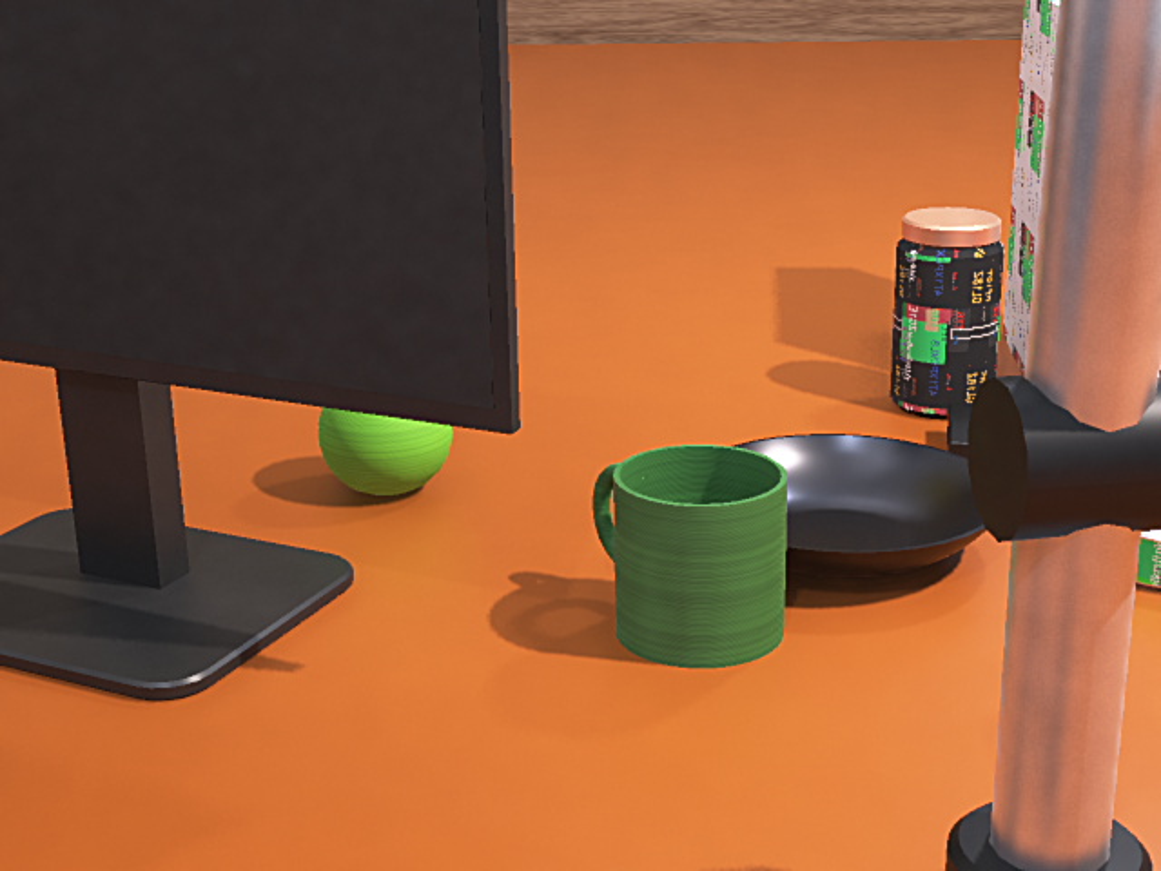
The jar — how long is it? 5.7 inches
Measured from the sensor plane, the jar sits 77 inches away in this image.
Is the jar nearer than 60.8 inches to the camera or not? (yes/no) no
